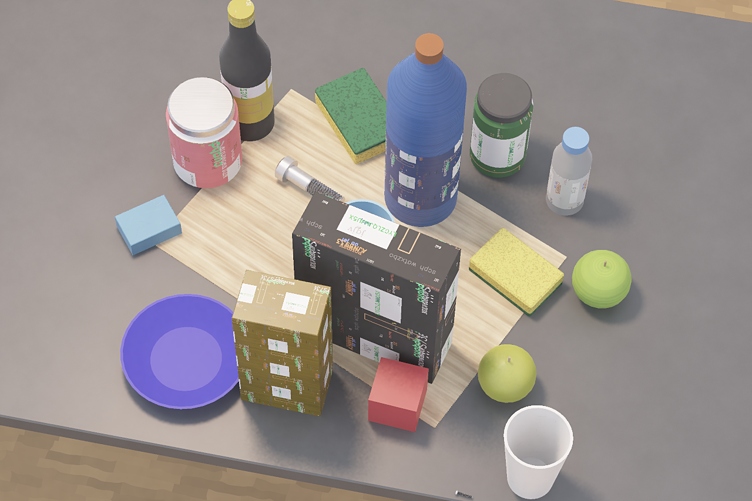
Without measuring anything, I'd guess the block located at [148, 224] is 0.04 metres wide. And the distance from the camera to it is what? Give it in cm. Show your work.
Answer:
True size: about 6.7 cm
Endpoints: (122, 236), (174, 213)
Apparent size = sqrt((174 - 122)^2 + (236 - 213)^2) = 57 px
Focal length: about 1960 px
Depth = focal length * true size / apparent size = 1960 * 6.7 / 57 = 230.4 cm
